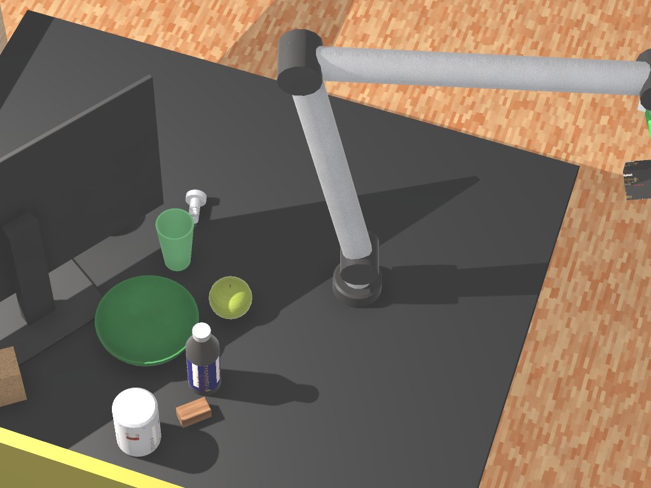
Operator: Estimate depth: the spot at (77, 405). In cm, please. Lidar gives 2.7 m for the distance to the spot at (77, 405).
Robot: 270 centimeters
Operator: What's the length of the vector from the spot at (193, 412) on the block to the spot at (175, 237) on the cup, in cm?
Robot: About 34 centimeters
